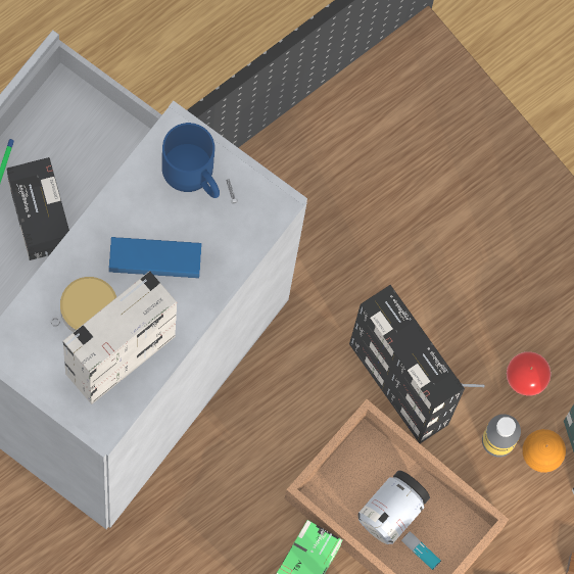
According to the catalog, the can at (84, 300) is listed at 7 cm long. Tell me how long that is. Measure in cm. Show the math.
Real size: about 7.0 cm (from the question)
So the length is 7.0 cm.
